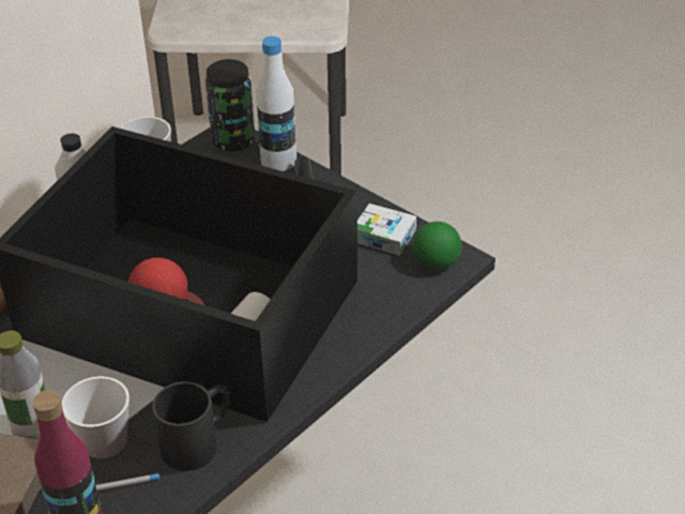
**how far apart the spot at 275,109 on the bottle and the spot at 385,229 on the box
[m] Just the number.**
0.27

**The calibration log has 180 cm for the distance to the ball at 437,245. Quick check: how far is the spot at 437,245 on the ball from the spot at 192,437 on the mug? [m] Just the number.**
0.5

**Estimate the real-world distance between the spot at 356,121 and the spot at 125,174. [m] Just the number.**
1.43

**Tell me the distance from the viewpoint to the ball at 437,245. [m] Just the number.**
1.8

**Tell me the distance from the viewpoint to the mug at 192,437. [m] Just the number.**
1.52

